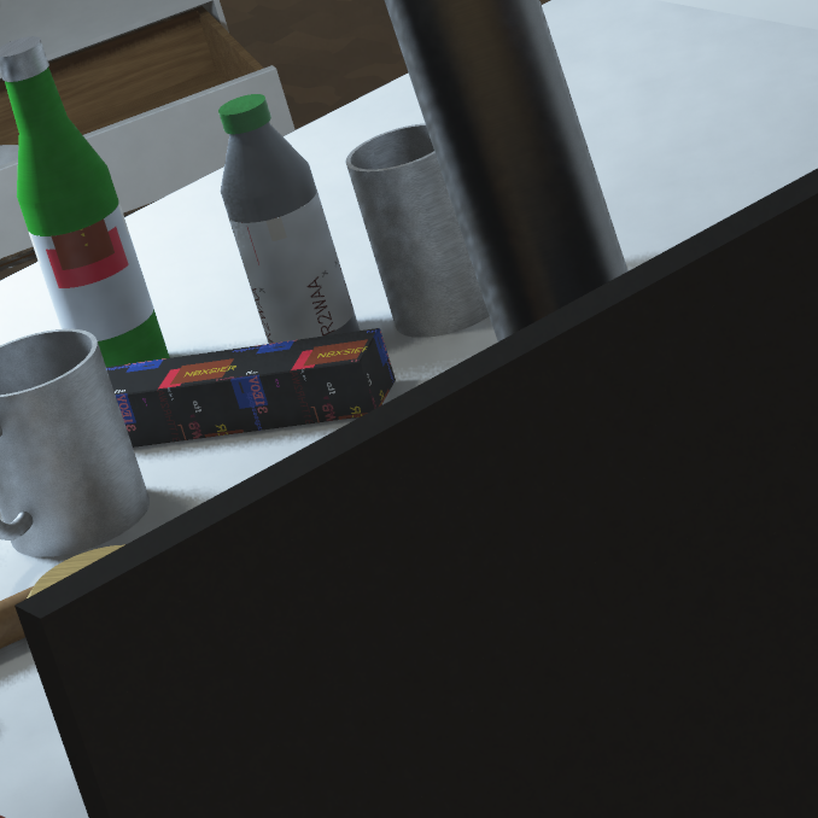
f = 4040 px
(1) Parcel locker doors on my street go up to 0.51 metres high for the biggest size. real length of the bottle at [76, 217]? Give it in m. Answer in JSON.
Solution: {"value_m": 0.22}
